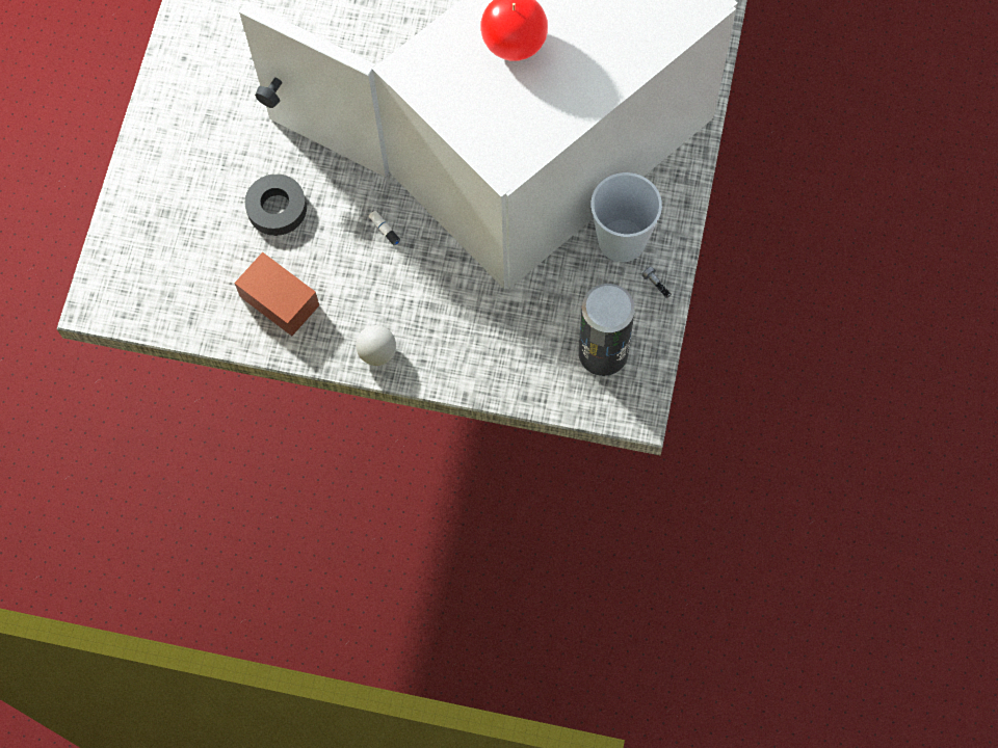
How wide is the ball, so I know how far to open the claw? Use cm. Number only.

4

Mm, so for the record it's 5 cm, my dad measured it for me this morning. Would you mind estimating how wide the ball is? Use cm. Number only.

5

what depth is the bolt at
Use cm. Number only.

228

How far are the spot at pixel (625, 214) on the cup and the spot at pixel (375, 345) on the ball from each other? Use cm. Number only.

38

